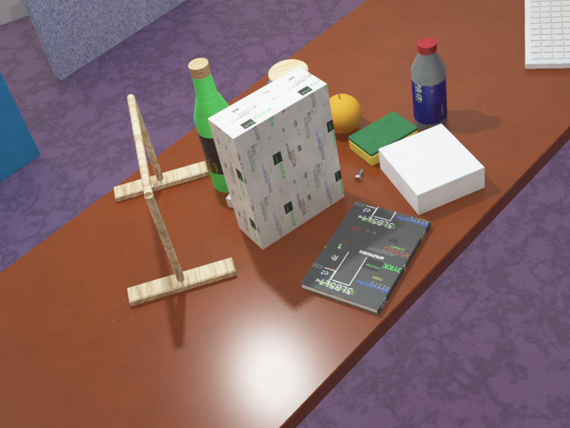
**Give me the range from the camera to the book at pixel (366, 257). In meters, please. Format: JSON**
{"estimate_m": 1.148}

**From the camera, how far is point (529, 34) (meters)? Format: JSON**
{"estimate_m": 1.466}

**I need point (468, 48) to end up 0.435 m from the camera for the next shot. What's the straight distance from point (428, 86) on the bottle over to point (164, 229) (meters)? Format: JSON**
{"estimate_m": 0.485}

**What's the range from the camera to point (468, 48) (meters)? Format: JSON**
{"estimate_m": 1.491}

